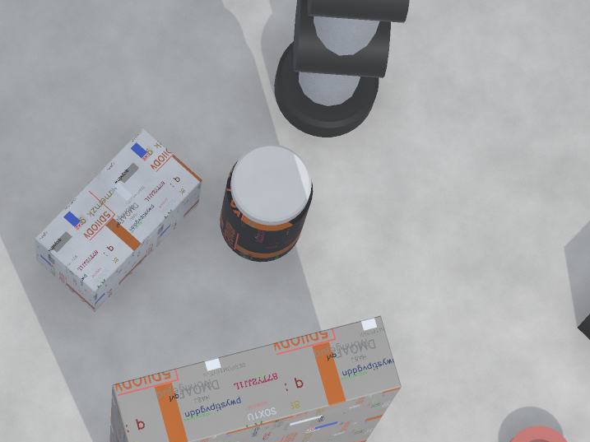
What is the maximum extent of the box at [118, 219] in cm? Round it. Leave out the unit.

13

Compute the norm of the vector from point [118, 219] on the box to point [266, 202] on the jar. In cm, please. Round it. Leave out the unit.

12

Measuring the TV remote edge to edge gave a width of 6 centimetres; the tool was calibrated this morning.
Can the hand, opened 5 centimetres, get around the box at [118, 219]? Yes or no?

no

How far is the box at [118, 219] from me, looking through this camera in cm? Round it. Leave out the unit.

192

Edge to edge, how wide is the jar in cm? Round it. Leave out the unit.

7

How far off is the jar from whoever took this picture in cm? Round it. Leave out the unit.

188

